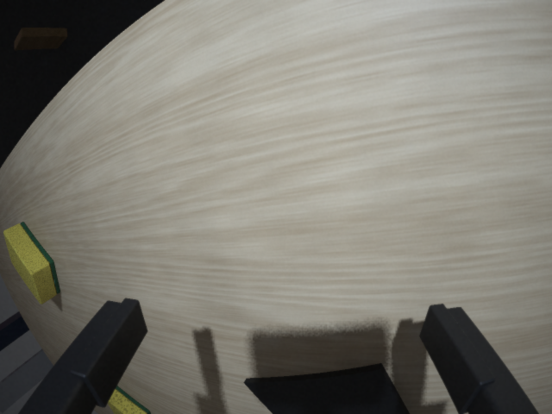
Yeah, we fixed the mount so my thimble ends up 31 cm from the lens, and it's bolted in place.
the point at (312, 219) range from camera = 12.1 cm
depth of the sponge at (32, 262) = 25 cm
